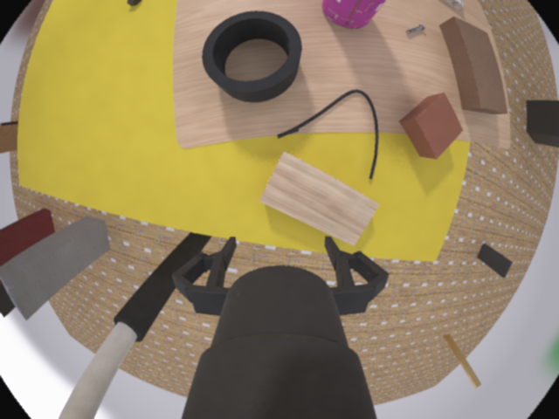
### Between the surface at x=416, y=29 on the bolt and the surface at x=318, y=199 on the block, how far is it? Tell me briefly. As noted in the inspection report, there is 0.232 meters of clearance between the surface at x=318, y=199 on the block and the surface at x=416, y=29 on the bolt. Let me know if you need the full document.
0.232 meters

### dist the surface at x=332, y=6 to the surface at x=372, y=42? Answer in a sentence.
I get 0.056 meters.

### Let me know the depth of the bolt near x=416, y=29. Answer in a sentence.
The camera is 0.122 meters from the bolt near x=416, y=29.

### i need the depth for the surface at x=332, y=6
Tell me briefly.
Depth: 0.11 meters.

